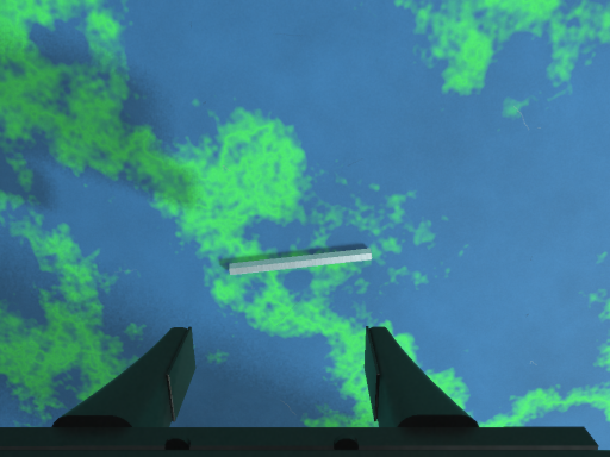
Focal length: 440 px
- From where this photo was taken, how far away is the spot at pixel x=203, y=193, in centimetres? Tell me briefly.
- Maybe 19.2 centimeters.
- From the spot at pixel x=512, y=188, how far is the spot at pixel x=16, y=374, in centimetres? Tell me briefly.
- 25.6 centimeters or so.
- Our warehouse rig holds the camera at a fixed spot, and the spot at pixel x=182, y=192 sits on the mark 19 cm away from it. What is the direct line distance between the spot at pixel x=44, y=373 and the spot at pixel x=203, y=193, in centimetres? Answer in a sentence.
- I get 12.8 centimeters.
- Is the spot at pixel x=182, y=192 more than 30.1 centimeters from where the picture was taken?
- No
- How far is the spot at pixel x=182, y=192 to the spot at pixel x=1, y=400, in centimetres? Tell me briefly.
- 15.2 centimeters
